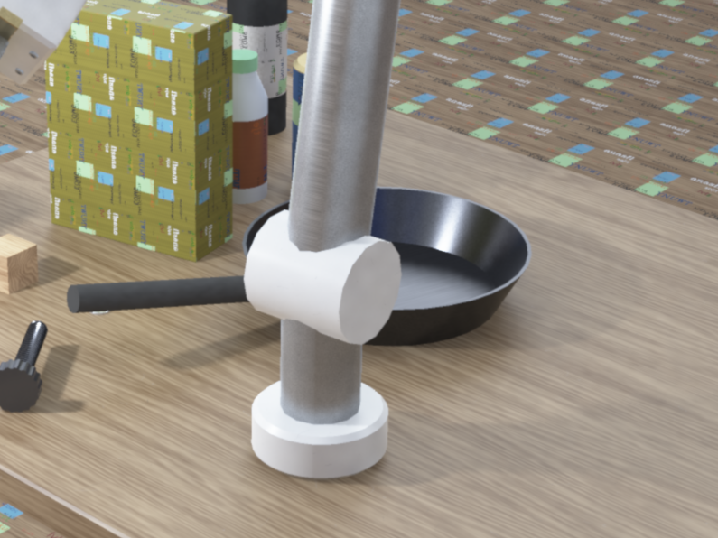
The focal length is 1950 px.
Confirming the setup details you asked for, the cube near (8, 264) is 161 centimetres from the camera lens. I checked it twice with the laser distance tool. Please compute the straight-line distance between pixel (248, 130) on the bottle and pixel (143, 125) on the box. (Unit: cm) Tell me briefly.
Straight line: 14 centimetres.

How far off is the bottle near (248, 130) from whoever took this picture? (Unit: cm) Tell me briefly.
The camera is 177 centimetres from the bottle near (248, 130).

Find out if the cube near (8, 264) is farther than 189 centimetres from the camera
No.

